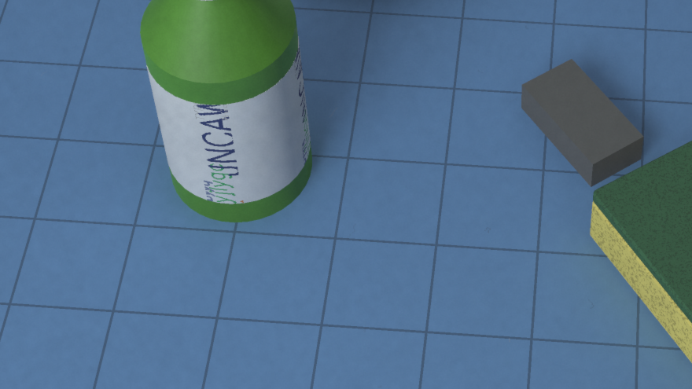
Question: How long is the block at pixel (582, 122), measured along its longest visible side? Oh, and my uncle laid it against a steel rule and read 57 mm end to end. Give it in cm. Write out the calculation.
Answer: Physical size = 5.7 cm (your figure)
Answer: 5.7 cm
